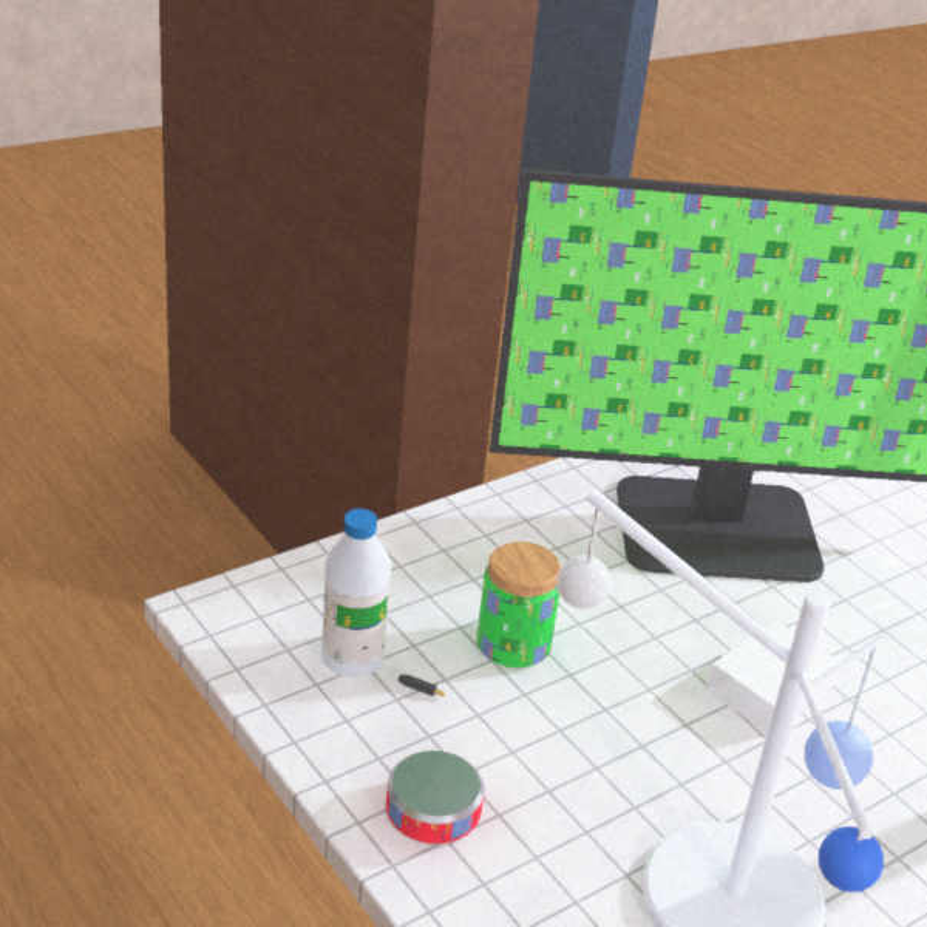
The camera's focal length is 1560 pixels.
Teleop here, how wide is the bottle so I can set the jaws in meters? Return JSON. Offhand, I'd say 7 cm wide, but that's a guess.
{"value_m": 0.06}
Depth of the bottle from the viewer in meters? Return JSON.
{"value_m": 1.45}
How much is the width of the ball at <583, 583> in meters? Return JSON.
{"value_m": 0.04}
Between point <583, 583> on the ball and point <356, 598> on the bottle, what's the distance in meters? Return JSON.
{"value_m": 0.31}
